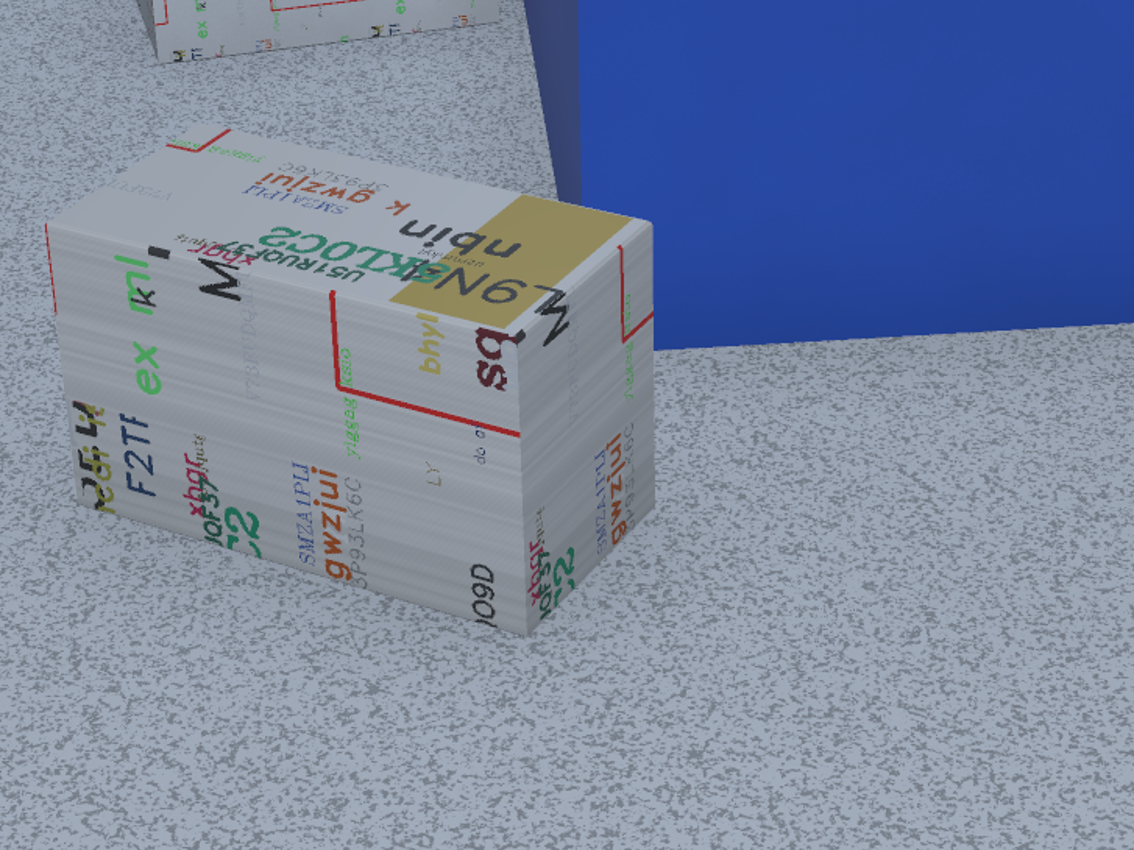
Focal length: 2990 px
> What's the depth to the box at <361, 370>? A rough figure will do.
about 0.65 metres
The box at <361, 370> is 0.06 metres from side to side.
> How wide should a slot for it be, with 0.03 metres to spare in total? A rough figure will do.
0.09 metres
